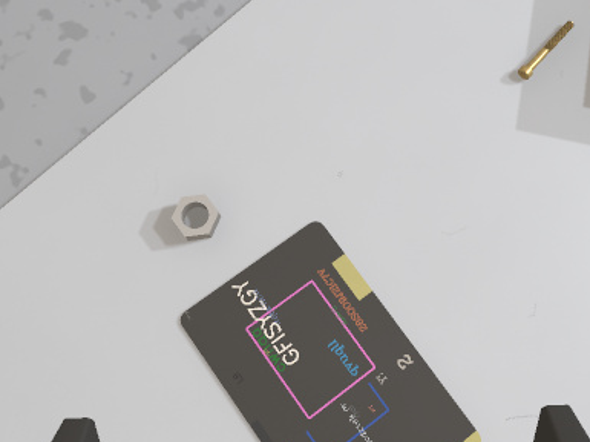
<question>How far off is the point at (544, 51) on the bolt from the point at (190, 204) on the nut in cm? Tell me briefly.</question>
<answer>Looks like 13.1cm.</answer>
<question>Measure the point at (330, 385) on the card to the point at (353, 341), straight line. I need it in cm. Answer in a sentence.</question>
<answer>It's about 1.5cm.</answer>
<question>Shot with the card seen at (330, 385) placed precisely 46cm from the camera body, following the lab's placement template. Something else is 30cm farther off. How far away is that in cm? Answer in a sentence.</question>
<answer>Going by the figure you gave, it's 76cm.</answer>
